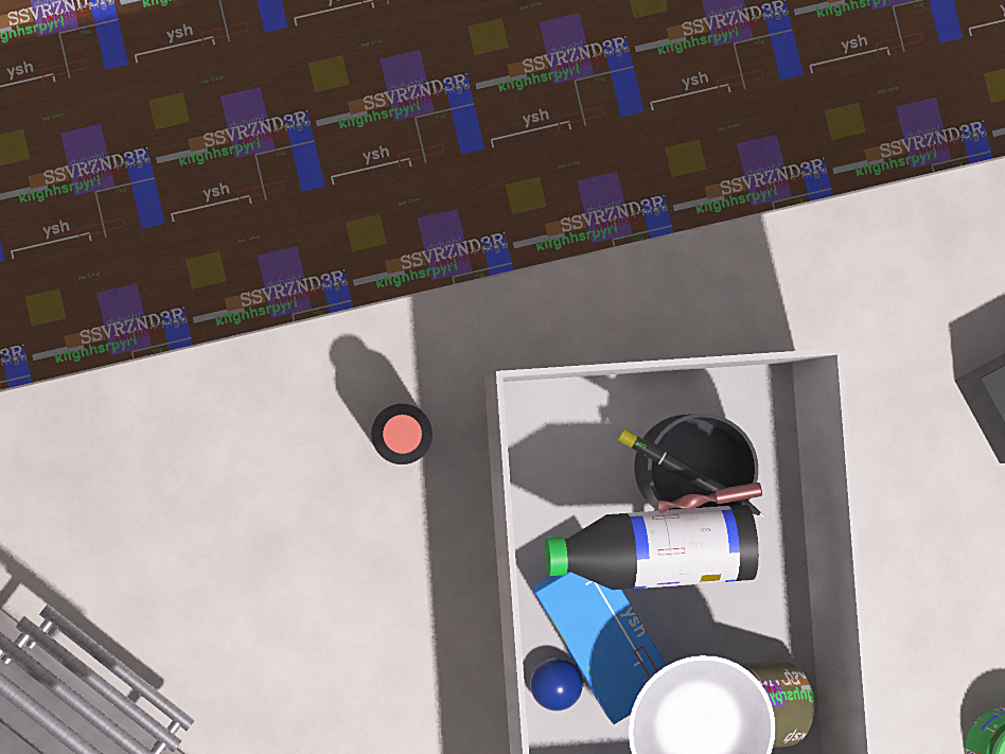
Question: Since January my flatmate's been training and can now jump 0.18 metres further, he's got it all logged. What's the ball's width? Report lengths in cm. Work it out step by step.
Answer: Depth ≈ 216.5 cm
Edges: (537, 665), (574, 702)
Size in pixels = √((574 - 537)² + (702 - 665)²) = 52 px
Focal length ≈ 2680 px
Physical size = depth × size in pixels / focal length = 216.5 × 52 / 2680 = 4.2 cm
